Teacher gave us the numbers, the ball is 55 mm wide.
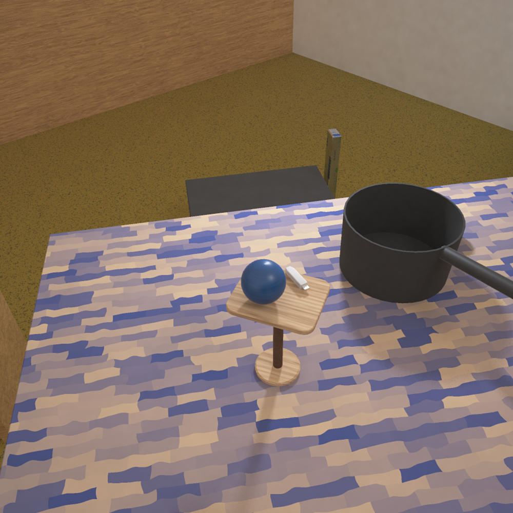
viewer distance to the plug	650 mm
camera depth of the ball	589 mm
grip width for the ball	55 mm
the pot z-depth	963 mm
